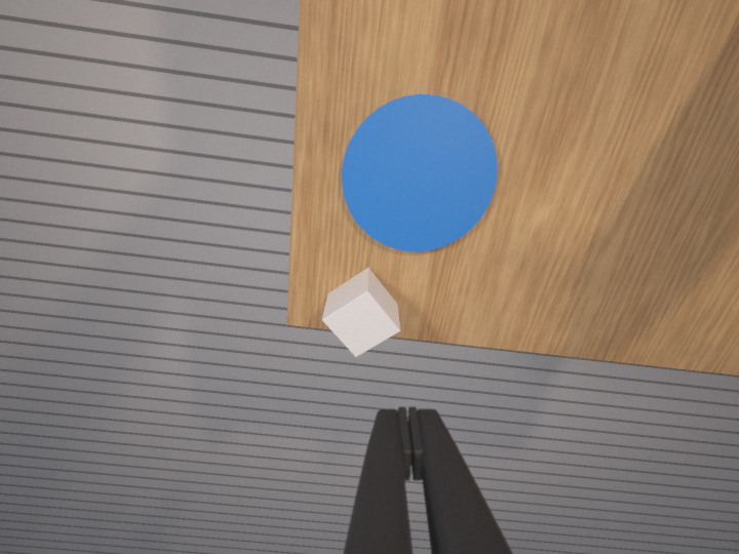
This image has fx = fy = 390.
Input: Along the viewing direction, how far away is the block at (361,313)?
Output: Roughly 23.8 centimetres from the viewpoint.
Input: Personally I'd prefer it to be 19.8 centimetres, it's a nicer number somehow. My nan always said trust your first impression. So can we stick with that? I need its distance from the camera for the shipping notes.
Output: Its depth is about 23.8 centimetres.
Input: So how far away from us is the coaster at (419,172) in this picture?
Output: Approximately 23.1 centimetres.
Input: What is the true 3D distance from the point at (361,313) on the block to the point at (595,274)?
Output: Around 16.4 centimetres.
